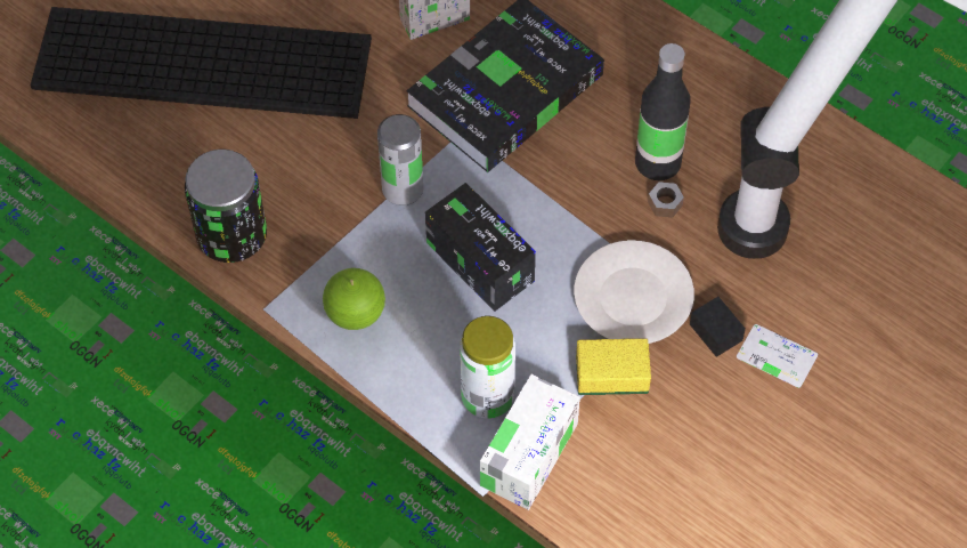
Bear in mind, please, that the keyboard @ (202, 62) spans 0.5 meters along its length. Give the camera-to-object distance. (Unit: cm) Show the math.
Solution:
Real size ≈ 50.0 cm (given)
Edges: (40, 47), (364, 76)
Size in the image = sqrt((364 - 40)^2 + (76 - 47)^2) = 325 px
Focal length ≈ 2020 px
Depth = focal length * real size / size in the image = 2020 * 50.0 / 325 = 310.8 cm
